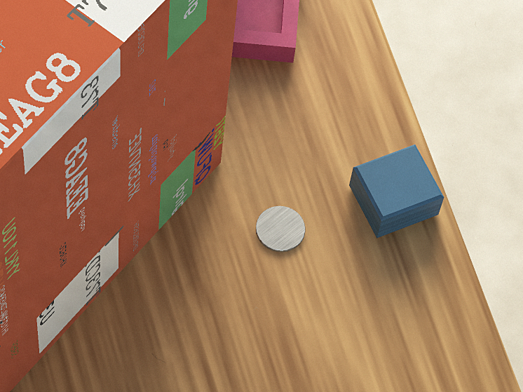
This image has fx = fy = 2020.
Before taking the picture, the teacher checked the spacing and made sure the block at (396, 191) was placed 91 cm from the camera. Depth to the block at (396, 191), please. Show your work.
Depth = 91.0 cm (as stated)
No estimate is needed, so the answer is 91.0 cm.
